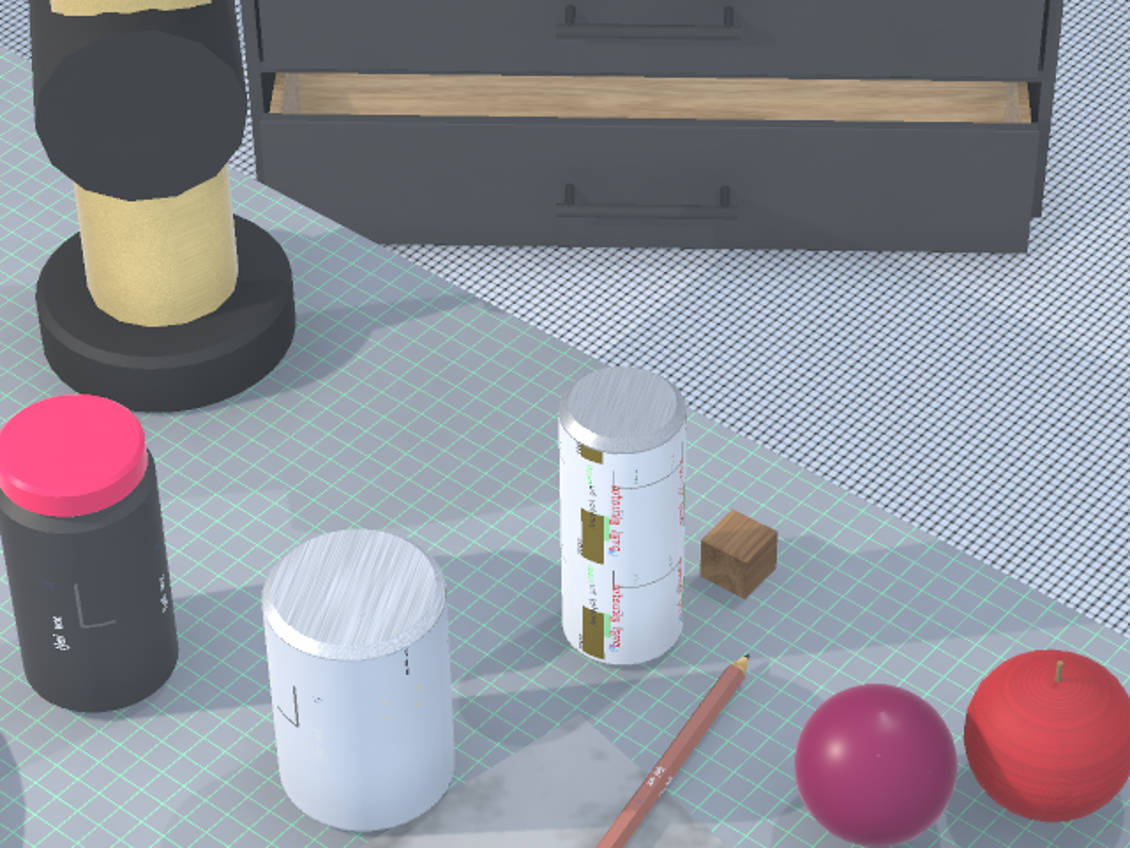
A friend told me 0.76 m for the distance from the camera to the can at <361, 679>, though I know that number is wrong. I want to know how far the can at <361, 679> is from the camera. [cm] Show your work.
Actual span ≈ 12.6 cm
Edges: (349, 530), (369, 829)
Span in the image = √((369 − 349)² + (829 − 530)²) = 300 px
Focal length ≈ 3360 px
Depth = focal length × actual span ÷ span in the image = 3360 × 12.6 ÷ 300 = 141.1 cm
